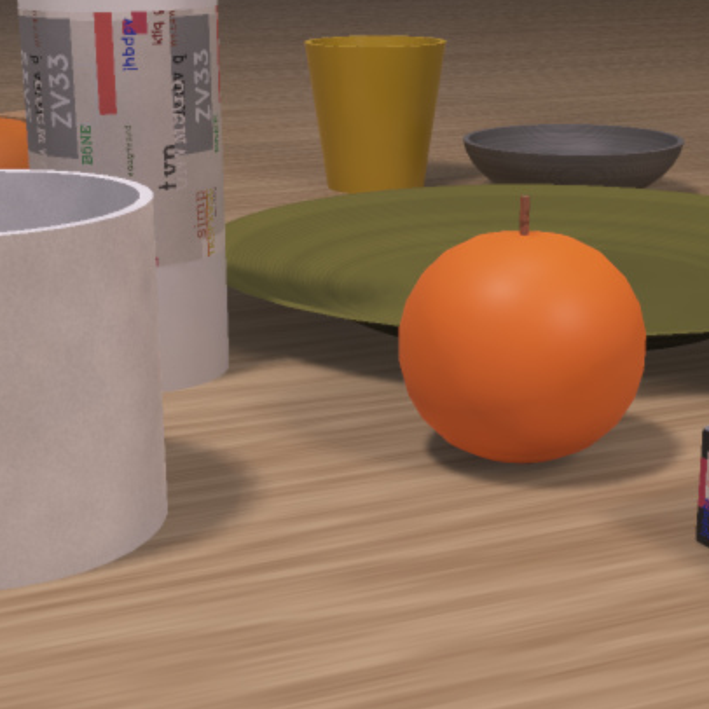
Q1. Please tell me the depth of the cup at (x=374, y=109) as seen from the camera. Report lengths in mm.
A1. 782

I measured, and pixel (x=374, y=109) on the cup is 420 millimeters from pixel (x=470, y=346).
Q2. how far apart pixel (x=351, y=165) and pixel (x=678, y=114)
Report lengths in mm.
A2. 396

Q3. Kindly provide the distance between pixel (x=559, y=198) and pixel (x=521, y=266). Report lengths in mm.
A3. 315

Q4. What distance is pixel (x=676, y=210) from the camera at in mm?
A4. 668

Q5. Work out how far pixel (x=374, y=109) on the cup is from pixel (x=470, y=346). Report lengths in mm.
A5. 420

